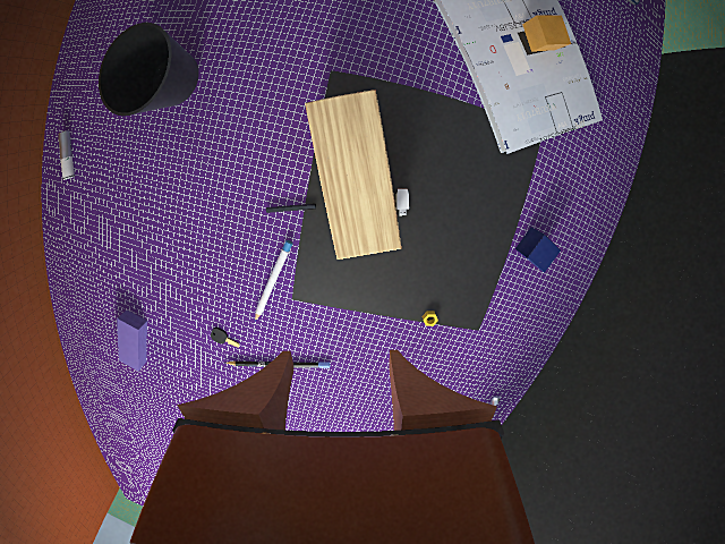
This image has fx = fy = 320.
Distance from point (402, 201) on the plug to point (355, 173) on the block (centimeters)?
9

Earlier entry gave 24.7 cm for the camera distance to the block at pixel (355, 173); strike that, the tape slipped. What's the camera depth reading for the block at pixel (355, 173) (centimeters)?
24.2

